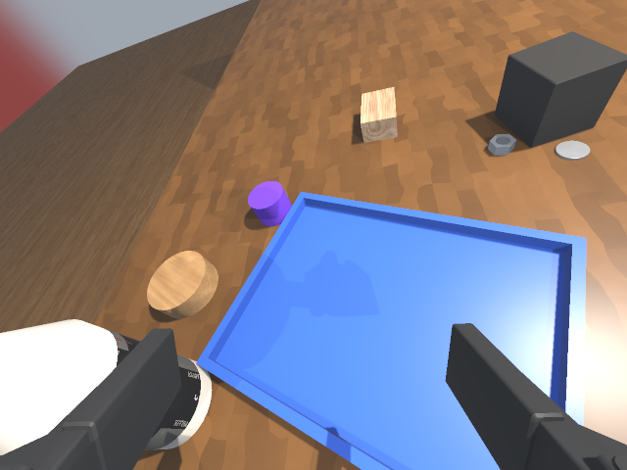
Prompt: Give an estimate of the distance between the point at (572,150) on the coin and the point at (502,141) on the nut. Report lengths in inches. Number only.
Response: 2.2

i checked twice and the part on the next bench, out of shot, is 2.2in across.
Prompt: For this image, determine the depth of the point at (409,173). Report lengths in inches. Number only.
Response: 11.7

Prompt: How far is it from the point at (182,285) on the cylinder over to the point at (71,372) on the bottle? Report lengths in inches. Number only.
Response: 5.3

